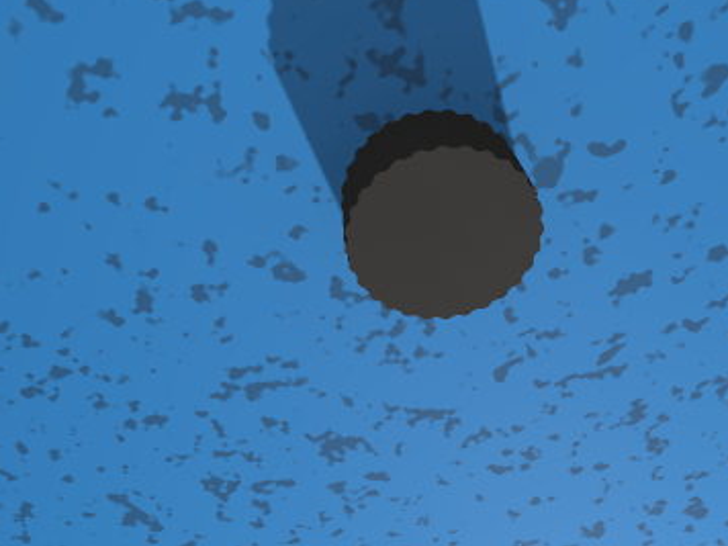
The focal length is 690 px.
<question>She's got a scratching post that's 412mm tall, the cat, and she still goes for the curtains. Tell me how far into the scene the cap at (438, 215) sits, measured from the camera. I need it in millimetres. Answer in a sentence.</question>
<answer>Relative to the camera, the cap at (438, 215) sits at a depth of 158mm.</answer>
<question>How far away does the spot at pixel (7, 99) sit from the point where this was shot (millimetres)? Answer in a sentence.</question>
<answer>The distance from the camera to the spot at pixel (7, 99) is 160mm.</answer>
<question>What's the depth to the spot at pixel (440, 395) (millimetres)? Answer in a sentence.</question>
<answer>The distance from the camera to the spot at pixel (440, 395) is 220mm.</answer>
